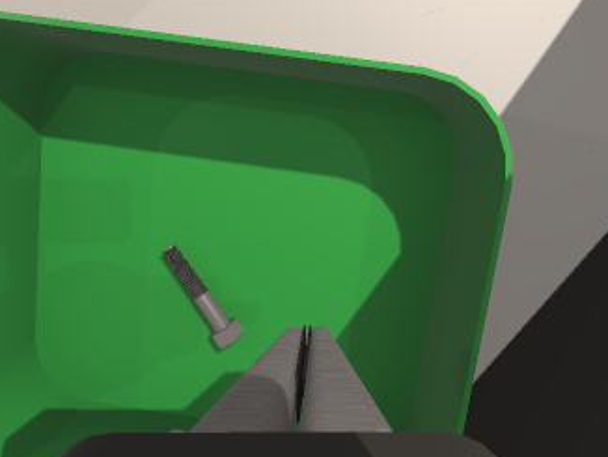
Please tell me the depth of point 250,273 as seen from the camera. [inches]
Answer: 10.8 in
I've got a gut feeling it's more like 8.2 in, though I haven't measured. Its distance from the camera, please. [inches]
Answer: 10.8 in
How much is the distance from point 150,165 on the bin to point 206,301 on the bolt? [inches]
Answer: 3.2 in
